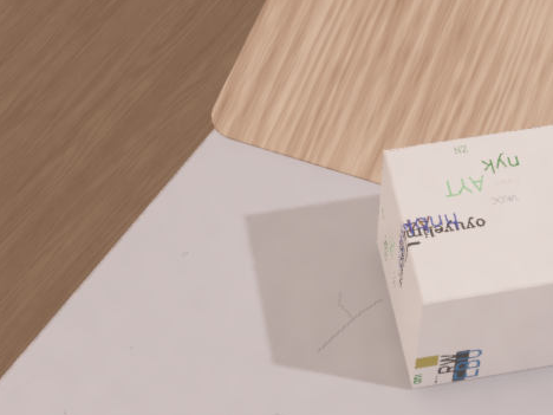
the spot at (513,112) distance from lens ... 30.2 inches
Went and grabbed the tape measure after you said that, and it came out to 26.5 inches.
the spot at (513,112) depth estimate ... 26.5 inches
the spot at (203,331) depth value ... 24.5 inches
